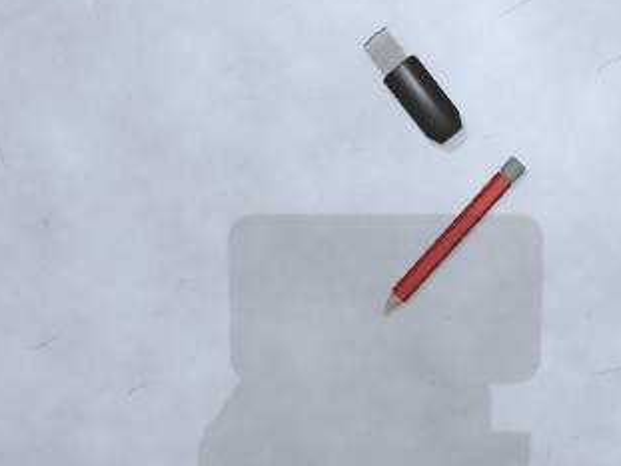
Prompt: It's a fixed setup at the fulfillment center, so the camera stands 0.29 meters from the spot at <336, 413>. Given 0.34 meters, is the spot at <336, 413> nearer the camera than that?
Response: Yes

